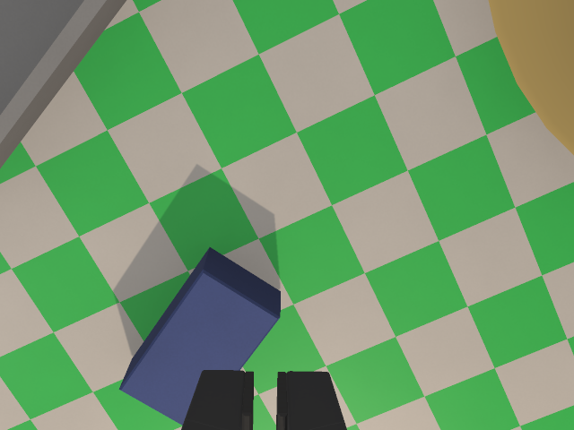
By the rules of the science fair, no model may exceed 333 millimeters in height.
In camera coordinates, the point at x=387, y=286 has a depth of 266 millimeters.
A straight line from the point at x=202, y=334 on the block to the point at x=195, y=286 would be 20 millimeters long.
